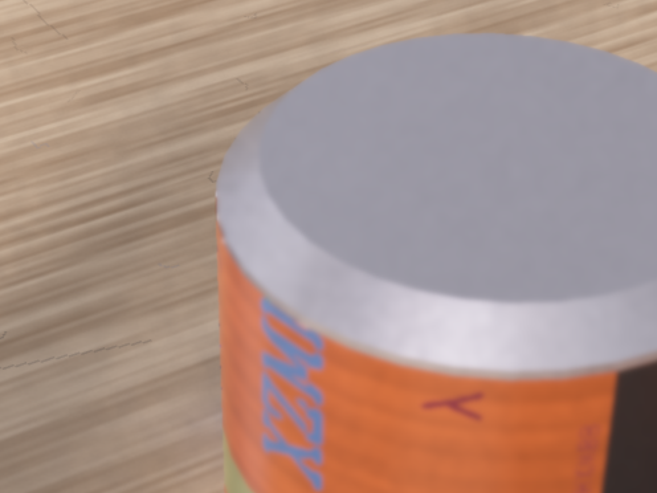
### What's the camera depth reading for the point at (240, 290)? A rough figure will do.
~0.17 m

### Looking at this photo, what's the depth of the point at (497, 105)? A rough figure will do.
~0.19 m

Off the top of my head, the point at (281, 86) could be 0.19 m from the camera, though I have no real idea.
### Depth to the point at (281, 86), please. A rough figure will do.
~0.45 m

